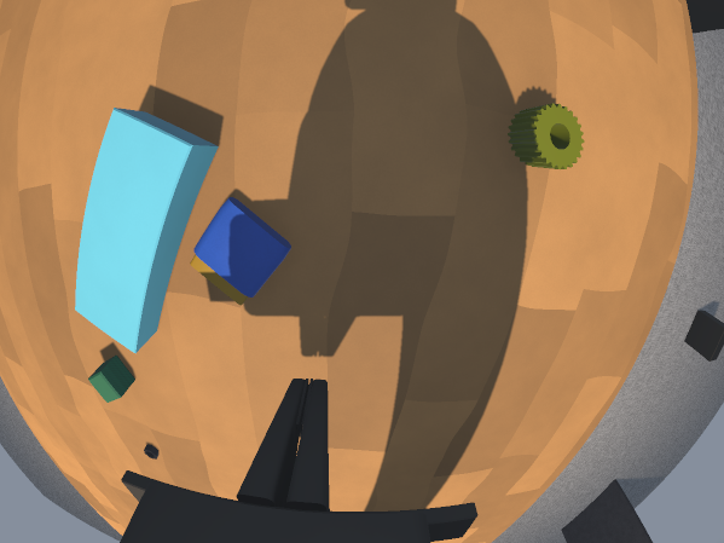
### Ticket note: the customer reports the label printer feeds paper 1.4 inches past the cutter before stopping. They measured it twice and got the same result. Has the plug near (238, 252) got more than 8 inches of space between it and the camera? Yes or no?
No.

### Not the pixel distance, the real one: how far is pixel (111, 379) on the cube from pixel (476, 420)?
The segment joining pixel (111, 379) on the cube and pixel (476, 420) has a length of 10 inches.

